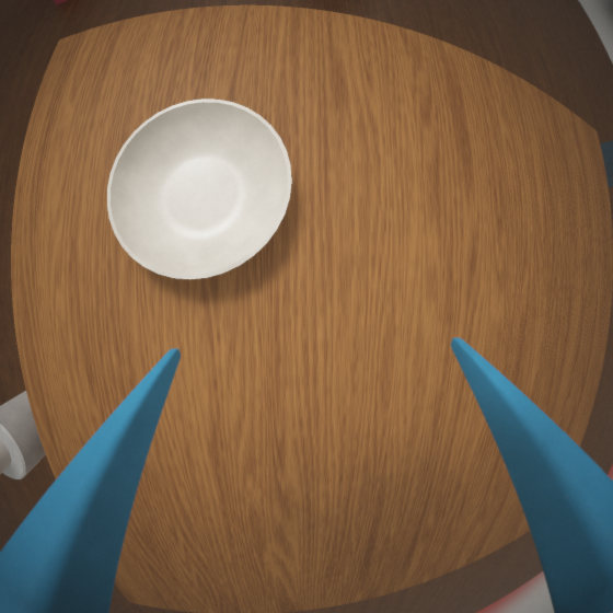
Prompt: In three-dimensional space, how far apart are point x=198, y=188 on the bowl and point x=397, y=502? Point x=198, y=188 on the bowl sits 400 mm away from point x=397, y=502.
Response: 400 mm

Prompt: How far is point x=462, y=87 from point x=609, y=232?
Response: Approximately 389 mm

